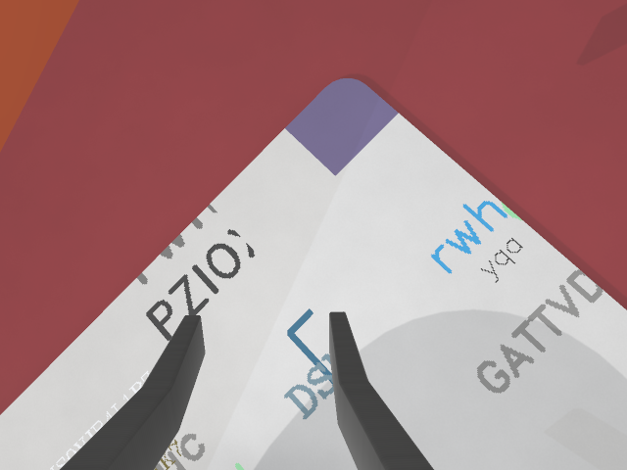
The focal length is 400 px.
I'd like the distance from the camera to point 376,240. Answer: Roughly 19.2 cm
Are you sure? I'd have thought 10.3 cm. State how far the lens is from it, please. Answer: Roughly 19.2 cm
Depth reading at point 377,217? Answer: Roughly 19.3 cm
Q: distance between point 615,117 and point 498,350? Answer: Roughly 12.1 cm
